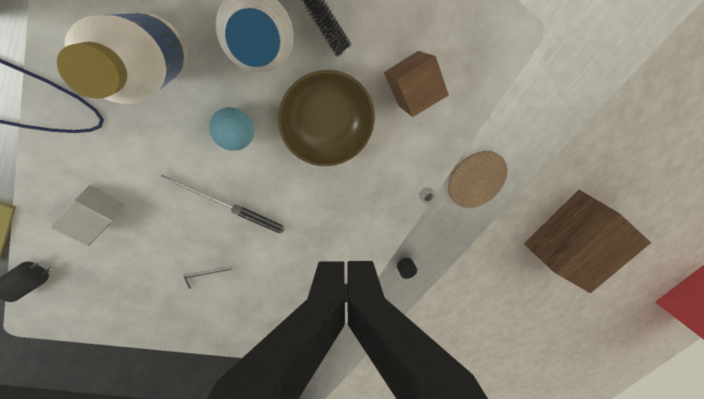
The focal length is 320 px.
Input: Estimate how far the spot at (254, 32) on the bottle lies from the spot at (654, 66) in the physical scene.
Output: 176.9 cm.
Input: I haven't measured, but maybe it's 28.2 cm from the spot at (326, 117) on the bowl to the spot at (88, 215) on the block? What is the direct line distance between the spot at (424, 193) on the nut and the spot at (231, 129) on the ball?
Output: 25.6 cm.
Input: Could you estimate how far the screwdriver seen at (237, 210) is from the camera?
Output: 38 cm.
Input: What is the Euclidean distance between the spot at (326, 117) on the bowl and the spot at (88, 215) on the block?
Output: 26.1 cm.
